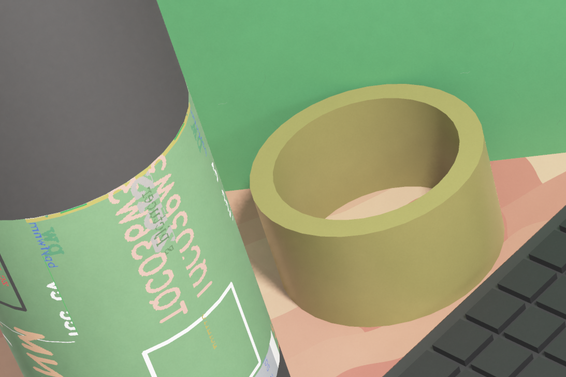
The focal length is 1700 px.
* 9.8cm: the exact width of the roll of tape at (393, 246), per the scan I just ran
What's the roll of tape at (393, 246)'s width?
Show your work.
True size = 9.8 cm (from the question)
So the width is 9.8 cm.
